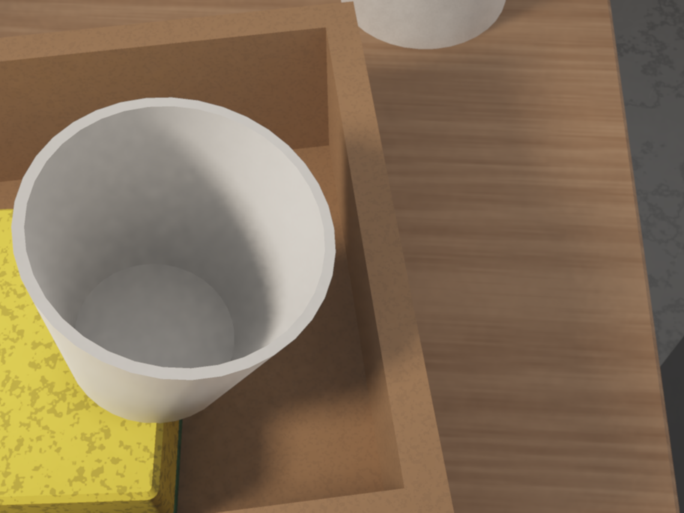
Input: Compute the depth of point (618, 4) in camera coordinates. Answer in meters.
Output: 1.652
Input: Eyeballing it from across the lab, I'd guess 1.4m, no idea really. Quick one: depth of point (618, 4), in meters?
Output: 1.652
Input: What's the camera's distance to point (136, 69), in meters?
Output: 0.333
